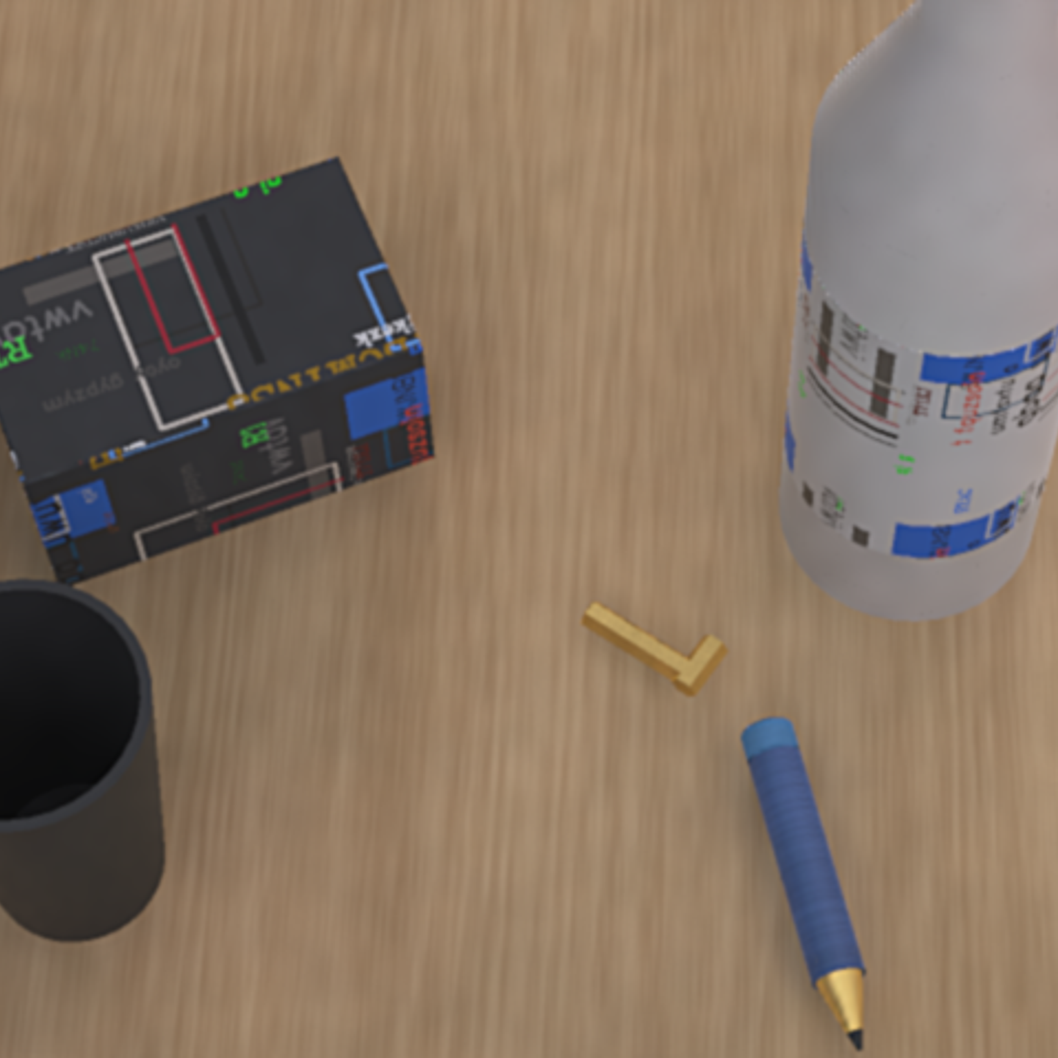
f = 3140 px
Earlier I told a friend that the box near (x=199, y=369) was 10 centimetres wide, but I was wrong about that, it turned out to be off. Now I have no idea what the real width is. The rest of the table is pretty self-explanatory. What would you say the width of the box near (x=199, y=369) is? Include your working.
Distance ≈ 87.9 cm
Edges: (6, 437), (399, 298)
Size in the image = √((399 − 6)² + (437 − 298)²) = 417 px
True size = distance × size in the image ÷ focal length = 87.9 × 417 ÷ 3140 = 11.7 cm
